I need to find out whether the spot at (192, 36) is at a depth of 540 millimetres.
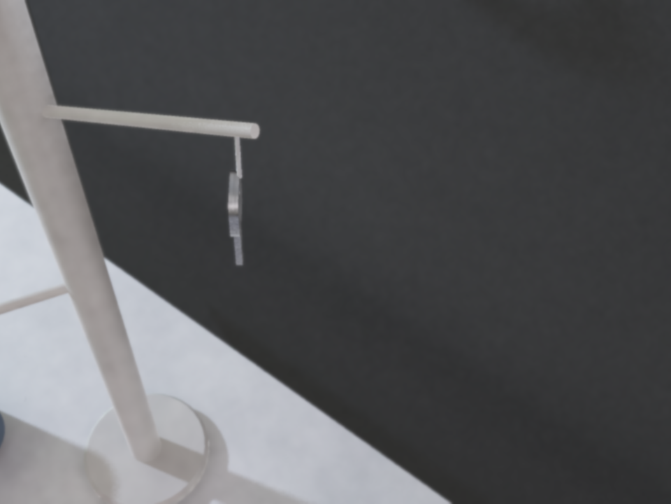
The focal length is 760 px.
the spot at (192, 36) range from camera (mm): 644
